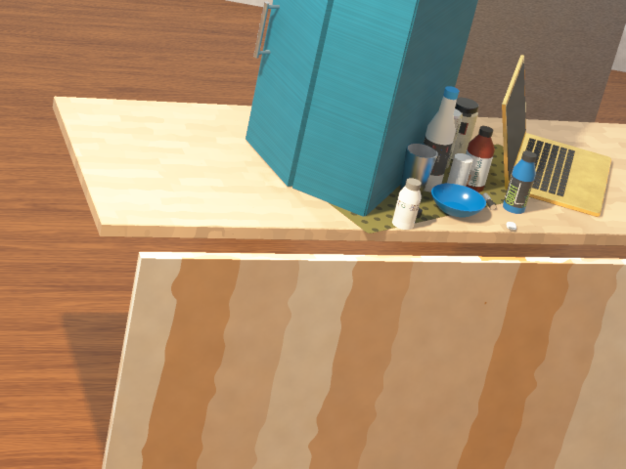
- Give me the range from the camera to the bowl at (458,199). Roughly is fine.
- 344 cm.
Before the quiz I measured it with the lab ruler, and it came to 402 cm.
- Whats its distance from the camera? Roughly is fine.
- 402 cm.
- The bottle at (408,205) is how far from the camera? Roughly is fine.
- 381 cm.
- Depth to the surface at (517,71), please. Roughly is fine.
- 425 cm.
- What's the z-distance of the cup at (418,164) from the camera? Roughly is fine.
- 394 cm.
